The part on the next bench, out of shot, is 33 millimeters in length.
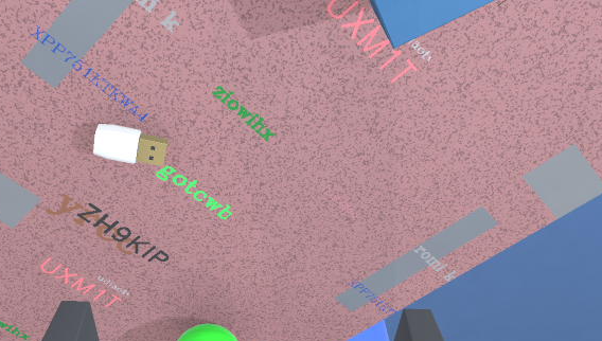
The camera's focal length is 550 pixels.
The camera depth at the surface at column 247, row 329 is 316 millimeters.
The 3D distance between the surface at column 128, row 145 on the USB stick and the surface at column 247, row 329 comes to 142 millimeters.
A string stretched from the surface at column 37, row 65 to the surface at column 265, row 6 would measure 94 millimeters.
